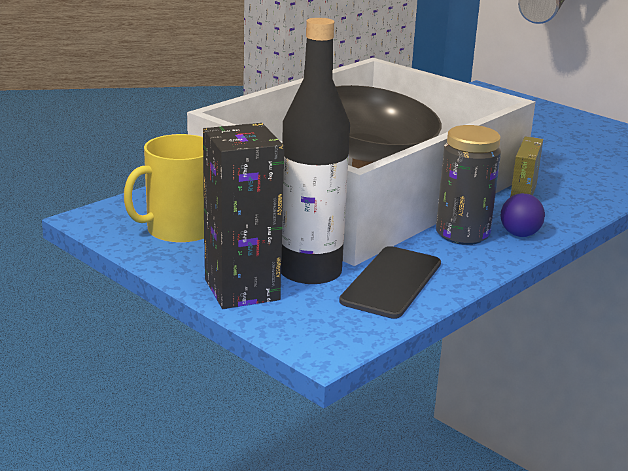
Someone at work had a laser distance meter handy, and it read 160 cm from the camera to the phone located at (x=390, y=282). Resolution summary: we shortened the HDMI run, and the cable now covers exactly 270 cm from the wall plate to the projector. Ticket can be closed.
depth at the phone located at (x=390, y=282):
160 cm
